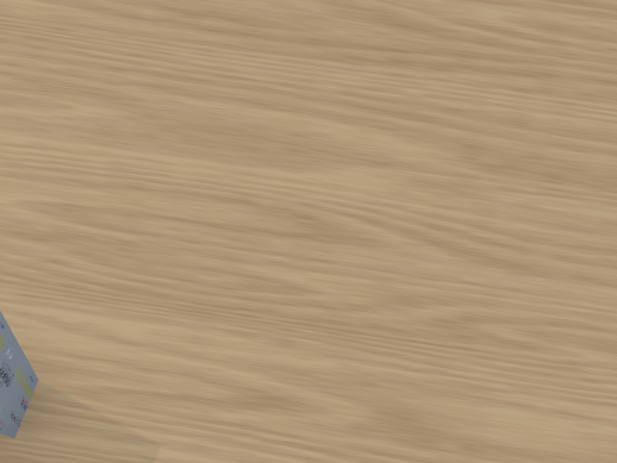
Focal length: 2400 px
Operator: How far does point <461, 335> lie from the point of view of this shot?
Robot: 144 centimeters
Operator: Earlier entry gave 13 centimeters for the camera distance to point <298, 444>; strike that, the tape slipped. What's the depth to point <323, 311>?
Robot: 144 centimeters
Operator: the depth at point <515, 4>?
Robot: 150 centimeters
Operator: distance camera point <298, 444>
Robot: 142 centimeters
